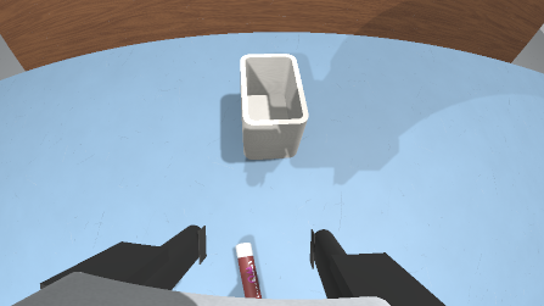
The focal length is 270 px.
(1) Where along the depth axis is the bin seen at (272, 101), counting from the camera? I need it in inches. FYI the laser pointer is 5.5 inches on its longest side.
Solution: 13.2
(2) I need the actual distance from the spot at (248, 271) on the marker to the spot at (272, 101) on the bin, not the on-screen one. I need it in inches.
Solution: 7.9
